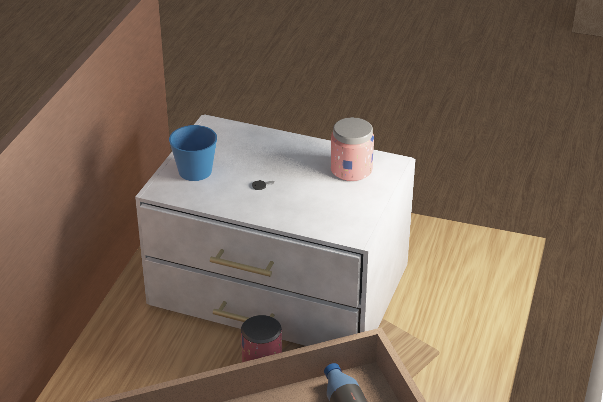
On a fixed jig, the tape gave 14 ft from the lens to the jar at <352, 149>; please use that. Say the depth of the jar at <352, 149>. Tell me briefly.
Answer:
The camera is separated from the jar at <352, 149> by 14 ft.
